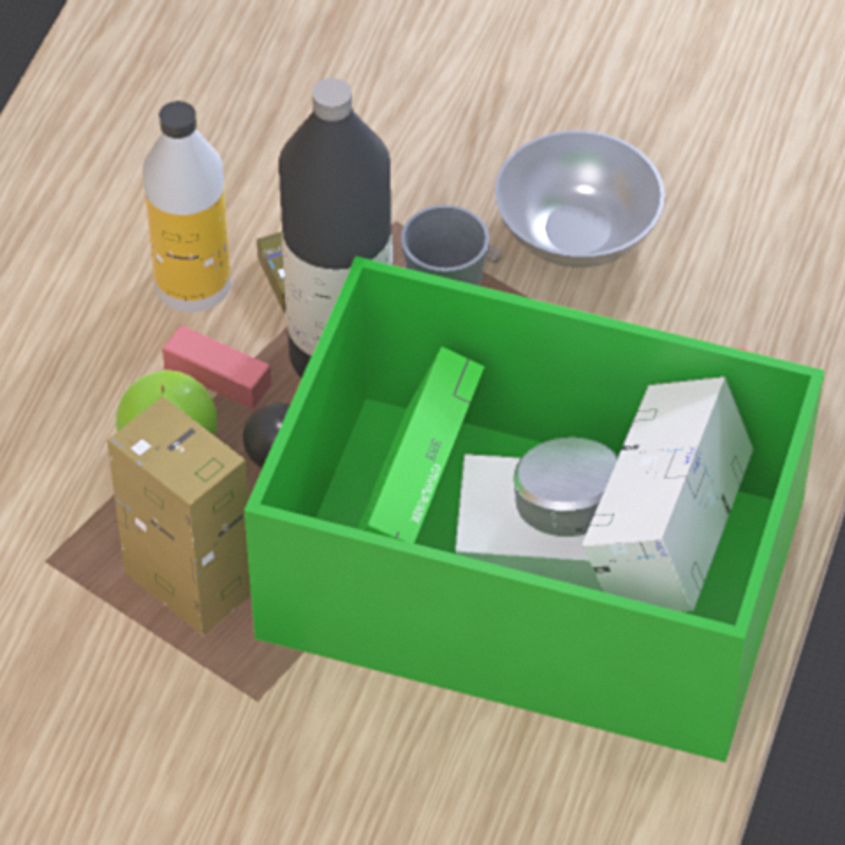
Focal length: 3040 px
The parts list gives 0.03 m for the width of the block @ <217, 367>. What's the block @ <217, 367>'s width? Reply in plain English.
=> 0.03 m
